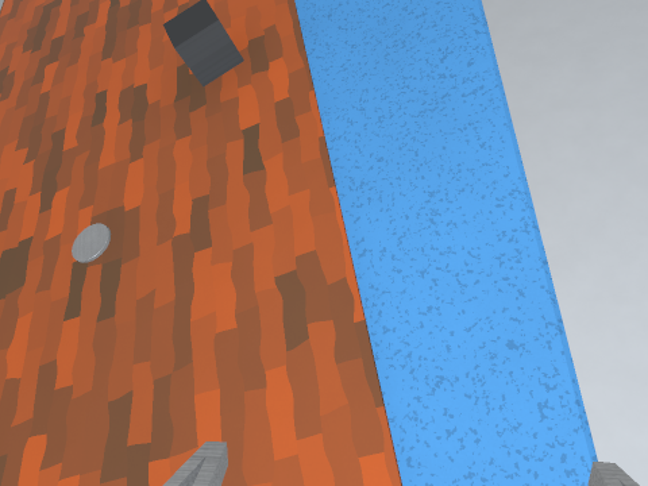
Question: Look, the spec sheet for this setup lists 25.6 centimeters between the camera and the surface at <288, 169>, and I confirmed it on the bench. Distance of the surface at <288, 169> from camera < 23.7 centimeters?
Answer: no

